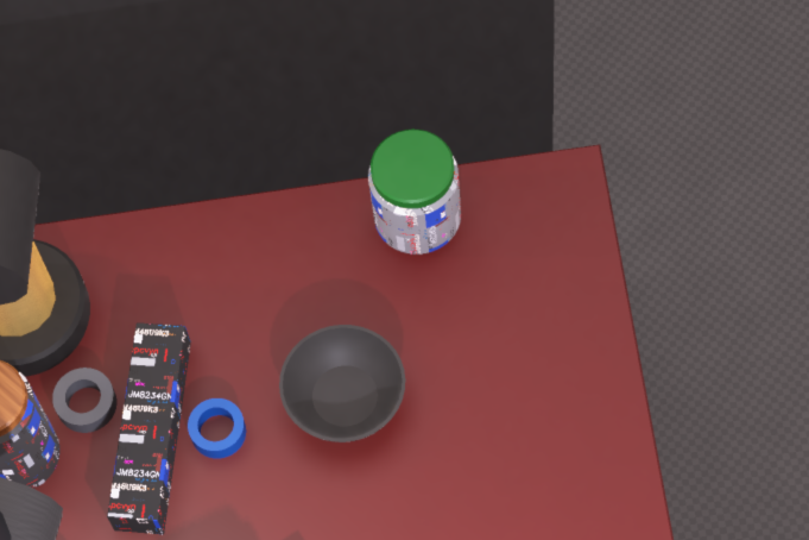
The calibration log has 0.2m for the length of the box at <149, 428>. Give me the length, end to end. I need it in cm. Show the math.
Actual size ≈ 20.0 cm (as stated)
So the length is 20.0 cm.
